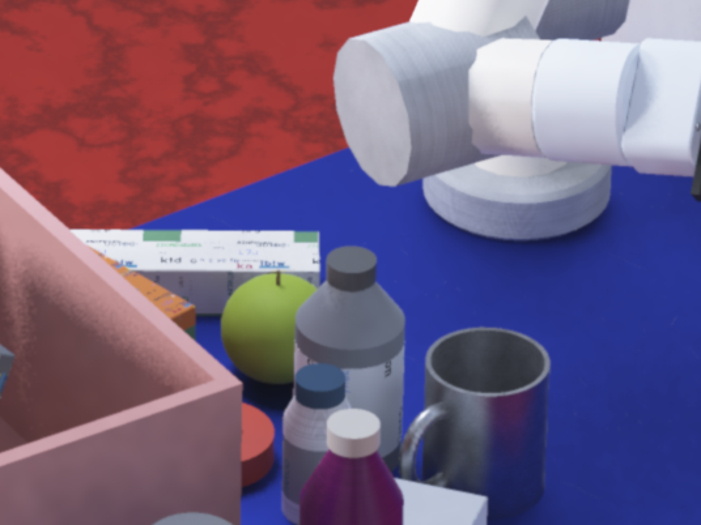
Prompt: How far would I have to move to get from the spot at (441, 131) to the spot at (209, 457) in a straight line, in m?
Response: Somewhere around 0.28 meters.

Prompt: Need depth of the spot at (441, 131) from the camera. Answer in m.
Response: The depth is 3.72 meters.

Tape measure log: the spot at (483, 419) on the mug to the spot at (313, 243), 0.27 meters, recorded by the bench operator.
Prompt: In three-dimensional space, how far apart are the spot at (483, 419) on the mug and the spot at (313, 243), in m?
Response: Straight line: 0.27 meters.

